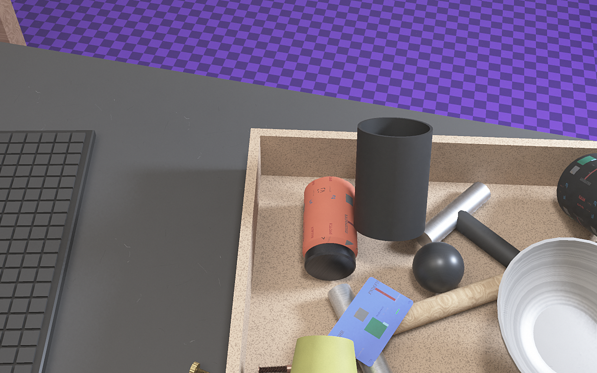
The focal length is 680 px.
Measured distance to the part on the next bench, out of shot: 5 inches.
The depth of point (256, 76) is 77 inches.
